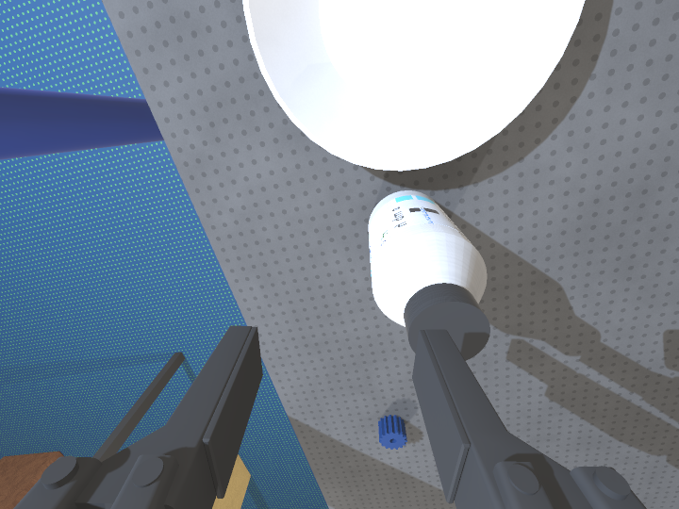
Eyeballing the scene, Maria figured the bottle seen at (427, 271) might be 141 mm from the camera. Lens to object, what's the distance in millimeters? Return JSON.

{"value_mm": 123}

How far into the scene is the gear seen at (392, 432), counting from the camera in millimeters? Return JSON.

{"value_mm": 290}

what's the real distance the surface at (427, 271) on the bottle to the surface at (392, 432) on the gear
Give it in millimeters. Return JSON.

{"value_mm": 237}

